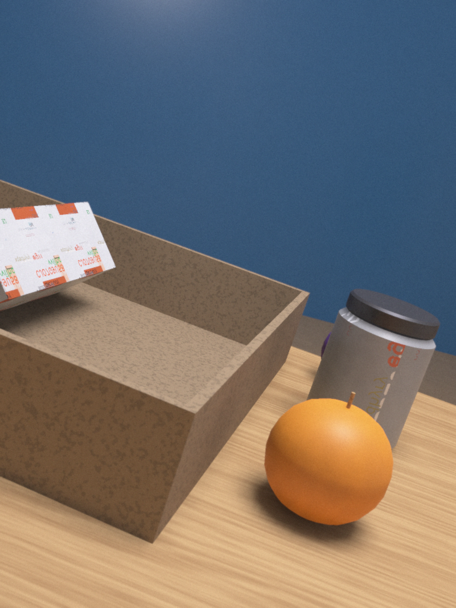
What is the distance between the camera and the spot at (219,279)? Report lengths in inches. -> Approximately 30.2 inches.
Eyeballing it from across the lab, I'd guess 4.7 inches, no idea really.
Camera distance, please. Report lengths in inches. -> Approximately 30.2 inches.
